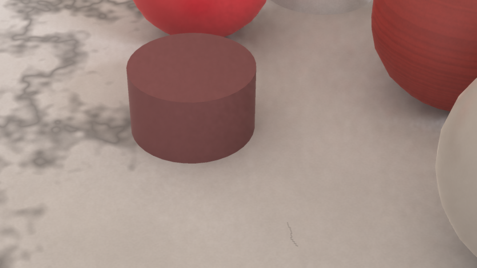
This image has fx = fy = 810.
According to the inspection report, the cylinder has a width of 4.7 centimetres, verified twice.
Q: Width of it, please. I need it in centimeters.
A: 4.7 centimetres
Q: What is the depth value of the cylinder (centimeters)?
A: 28.9 centimetres
